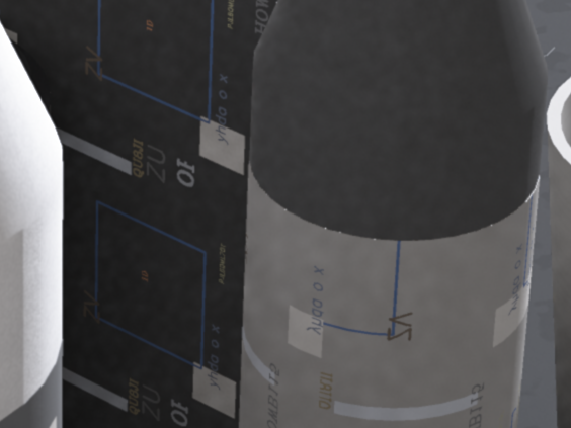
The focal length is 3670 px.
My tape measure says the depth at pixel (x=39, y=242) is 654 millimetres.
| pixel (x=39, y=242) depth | 654 millimetres. |
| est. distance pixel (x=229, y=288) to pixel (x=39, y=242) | 213 millimetres. |
